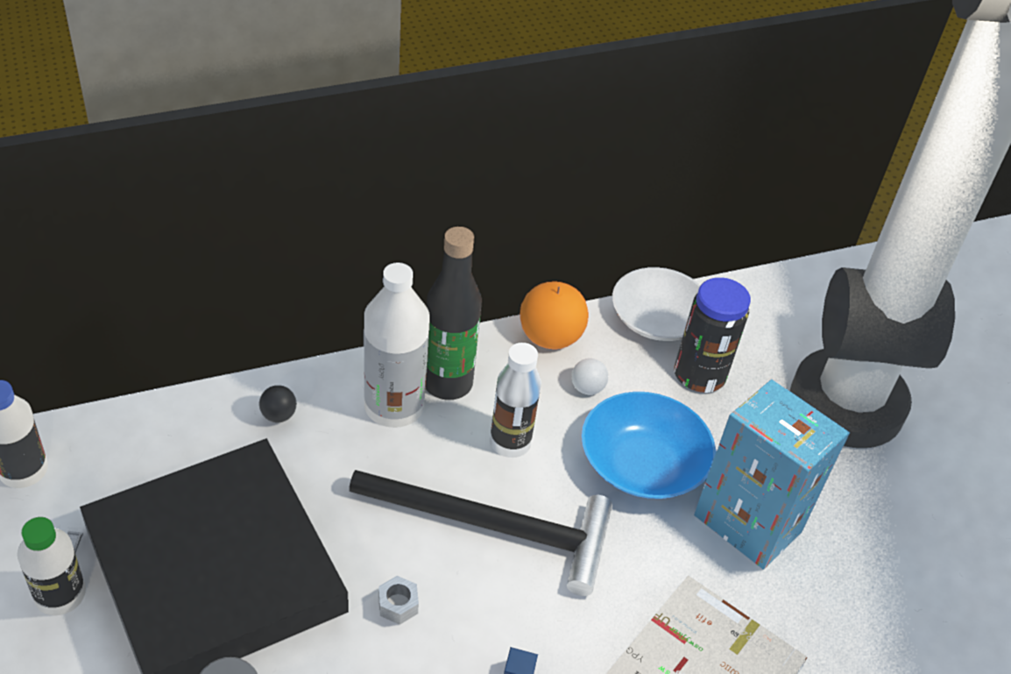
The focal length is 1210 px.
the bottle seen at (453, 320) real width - 0.05 m
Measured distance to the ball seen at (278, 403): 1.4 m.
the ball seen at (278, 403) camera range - 1.4 m
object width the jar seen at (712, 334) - 0.06 m
